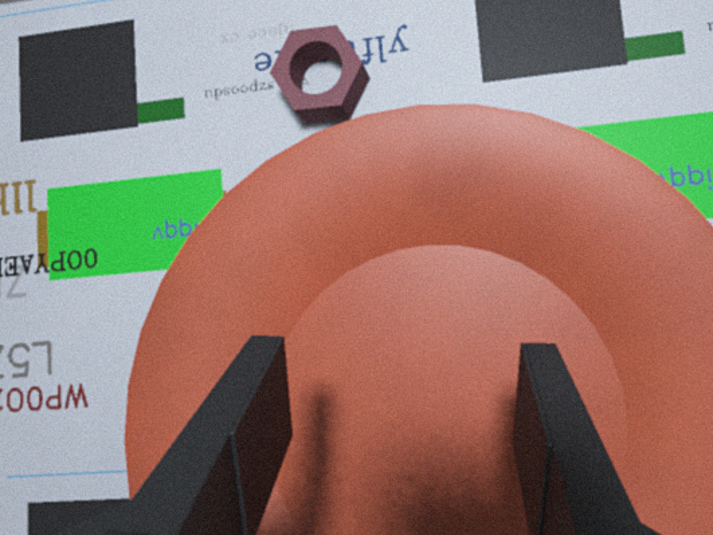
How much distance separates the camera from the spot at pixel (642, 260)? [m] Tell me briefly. Roughly 0.154 m.
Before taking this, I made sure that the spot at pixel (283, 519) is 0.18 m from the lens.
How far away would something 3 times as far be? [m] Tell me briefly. That would be 0.54 m.
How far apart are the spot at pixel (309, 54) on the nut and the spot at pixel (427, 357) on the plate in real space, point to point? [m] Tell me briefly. 0.105 m
